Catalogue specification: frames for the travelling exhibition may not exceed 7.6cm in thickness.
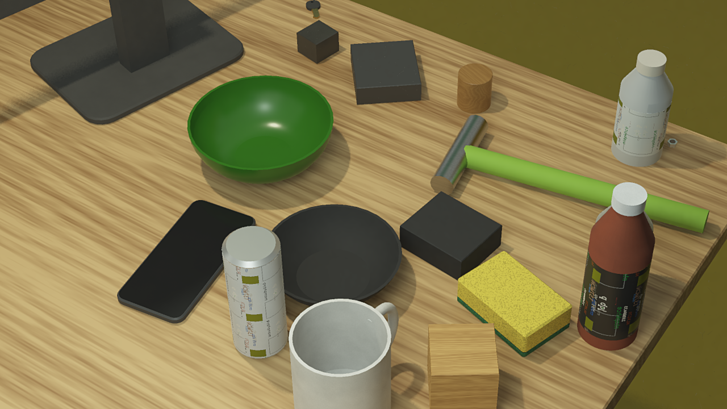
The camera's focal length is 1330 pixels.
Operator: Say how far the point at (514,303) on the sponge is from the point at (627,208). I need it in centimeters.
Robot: 17 centimeters.
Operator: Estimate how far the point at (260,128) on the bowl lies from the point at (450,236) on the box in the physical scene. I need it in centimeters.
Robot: 28.8 centimeters.
